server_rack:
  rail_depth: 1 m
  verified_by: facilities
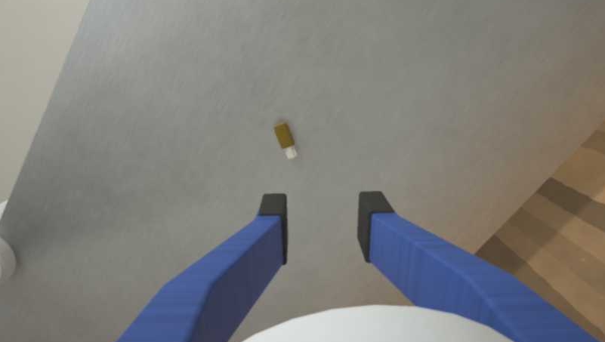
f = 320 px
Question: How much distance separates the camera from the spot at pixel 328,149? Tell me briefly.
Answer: I'd estimate 0.402 m.

